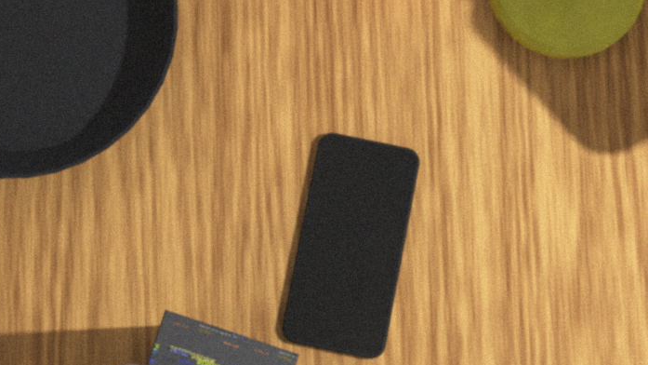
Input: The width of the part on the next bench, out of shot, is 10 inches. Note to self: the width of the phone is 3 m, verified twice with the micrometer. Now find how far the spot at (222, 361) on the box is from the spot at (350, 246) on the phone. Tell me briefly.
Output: Close to 8.4 inches.
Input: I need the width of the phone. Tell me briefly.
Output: About 3 inches, going by the photo. Is 3 m a typo?
